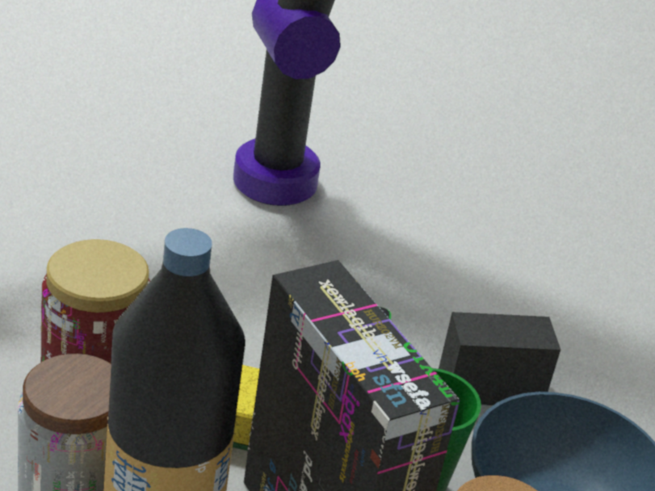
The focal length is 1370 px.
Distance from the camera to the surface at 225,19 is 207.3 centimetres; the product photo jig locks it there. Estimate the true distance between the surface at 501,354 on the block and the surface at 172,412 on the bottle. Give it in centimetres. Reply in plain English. 47.7 centimetres
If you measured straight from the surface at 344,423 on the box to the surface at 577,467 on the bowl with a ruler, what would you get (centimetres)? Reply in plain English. 36.6 centimetres
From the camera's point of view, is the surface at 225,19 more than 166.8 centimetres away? Yes.
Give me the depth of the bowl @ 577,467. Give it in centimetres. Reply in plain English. That's 135.8 centimetres.
